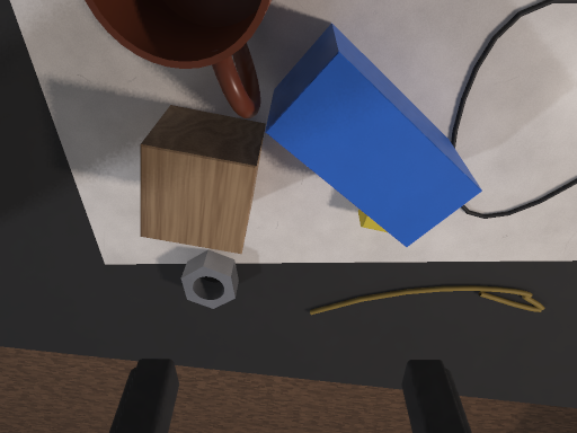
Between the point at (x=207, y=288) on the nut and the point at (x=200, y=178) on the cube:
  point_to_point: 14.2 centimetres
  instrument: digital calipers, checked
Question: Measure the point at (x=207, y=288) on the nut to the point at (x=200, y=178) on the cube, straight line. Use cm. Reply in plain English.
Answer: The point at (x=207, y=288) on the nut and the point at (x=200, y=178) on the cube are 14.2 centimetres apart.

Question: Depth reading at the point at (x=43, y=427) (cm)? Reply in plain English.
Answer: The point at (x=43, y=427) sits 190.1 centimetres from the camera.

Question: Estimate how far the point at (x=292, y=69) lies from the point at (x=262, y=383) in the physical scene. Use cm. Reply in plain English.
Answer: Taking depth into account, the point at (x=262, y=383) and the point at (x=292, y=69) are 159.1 centimetres apart.

